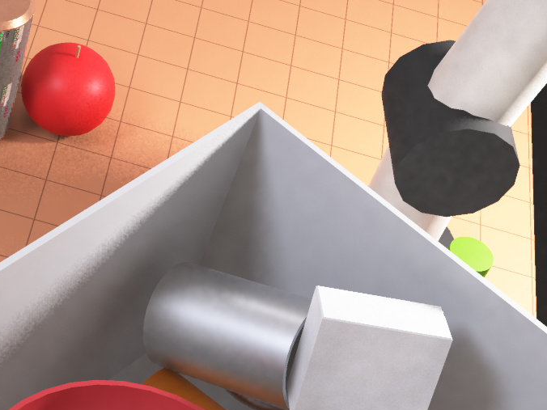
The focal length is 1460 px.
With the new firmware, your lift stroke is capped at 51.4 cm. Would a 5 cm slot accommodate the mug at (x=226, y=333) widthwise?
no
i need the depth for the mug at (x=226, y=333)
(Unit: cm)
83 cm
